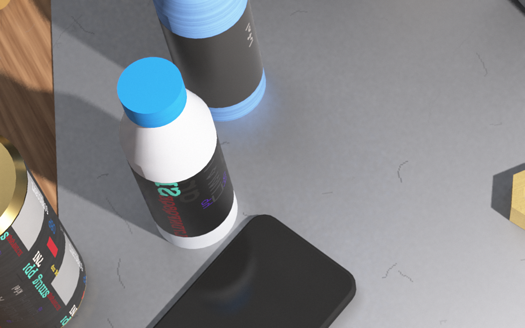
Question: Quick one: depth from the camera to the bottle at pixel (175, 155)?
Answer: 23.2 inches

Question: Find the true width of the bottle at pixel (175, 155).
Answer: 1.7 inches

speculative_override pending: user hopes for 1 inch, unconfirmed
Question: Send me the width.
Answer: 1.7 inches

